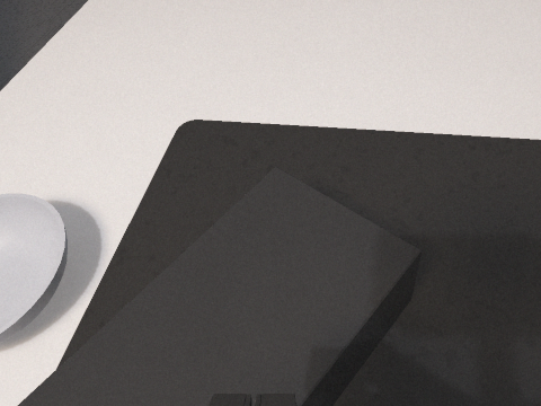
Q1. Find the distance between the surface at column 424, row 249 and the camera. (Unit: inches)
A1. 10.6 inches.

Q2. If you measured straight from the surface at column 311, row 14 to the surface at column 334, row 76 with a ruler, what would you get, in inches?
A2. 4 inches.

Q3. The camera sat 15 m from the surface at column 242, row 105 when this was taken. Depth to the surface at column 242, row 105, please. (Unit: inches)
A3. That 15 m doesn't fit this picture. I'd estimate 14.9 inches.

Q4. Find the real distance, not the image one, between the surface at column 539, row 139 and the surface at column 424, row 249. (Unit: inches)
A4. 4.9 inches.

